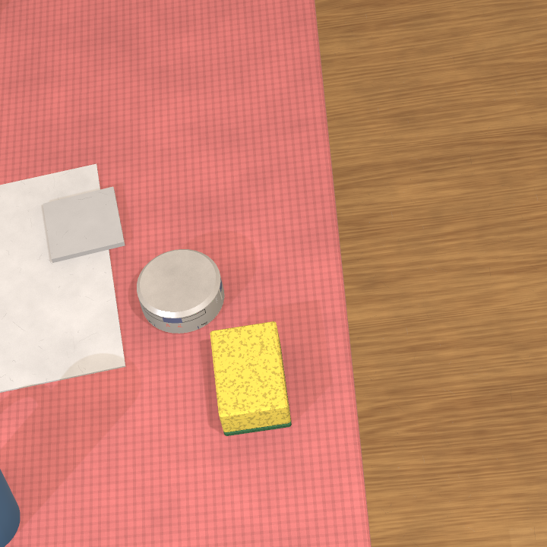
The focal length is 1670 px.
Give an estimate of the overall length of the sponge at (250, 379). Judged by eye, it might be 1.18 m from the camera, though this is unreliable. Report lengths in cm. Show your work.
Distance from the camera ≈ 158.7 cm
Edges: (242, 326), (256, 431)
Apparent size = √((256 - 242)² + (431 - 326)²) = 106 px
Physical size = distance from the camera · apparent size / focal length = 158.7 · 106 / 1670 = 10.1 cm
